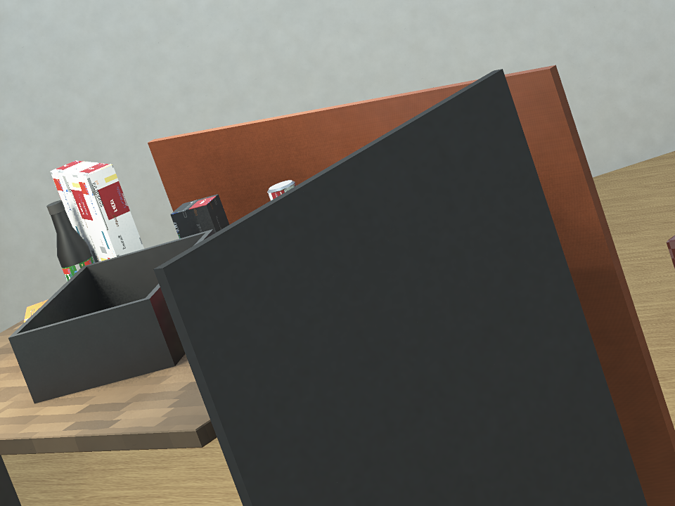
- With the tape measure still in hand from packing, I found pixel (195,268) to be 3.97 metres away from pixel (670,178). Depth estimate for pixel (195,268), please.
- The depth is 3.12 metres.
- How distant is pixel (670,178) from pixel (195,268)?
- It's 3.97 metres, as stated.
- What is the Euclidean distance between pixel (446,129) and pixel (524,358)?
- It comes to 0.41 metres.
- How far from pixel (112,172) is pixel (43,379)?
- Straight line: 0.48 metres.
